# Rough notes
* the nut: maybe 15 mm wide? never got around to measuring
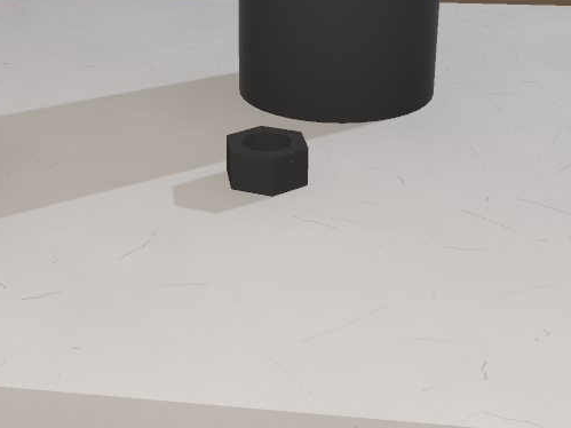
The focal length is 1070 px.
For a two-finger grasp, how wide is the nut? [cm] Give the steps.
Distance from the camera: about 26.2 cm
Endpoints: (227, 161), (307, 161)
Size in the image = 307 - 227 = 80 px
Real size = distance from the camera * size in the image / focal length = 26.2 * 80 / 1070 = 2.0 cm
